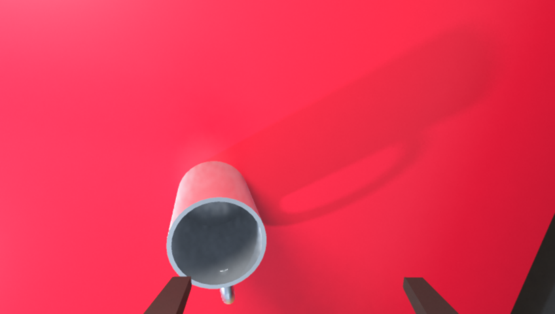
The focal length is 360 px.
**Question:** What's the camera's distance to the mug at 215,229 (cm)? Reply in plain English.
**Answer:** Around 33.6 centimeters.

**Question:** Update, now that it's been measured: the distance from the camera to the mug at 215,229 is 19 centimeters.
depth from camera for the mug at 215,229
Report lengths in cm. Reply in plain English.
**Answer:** I'll go with the given 19 centimeters.

